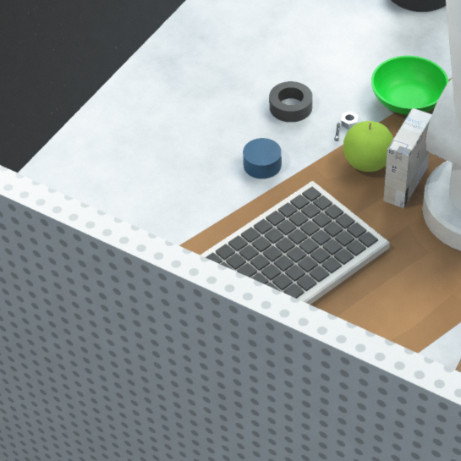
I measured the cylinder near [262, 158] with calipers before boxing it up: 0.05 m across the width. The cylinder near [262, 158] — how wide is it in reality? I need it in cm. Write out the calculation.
Physical size ≈ 5.0 cm (given)
Answer: 5.0 cm
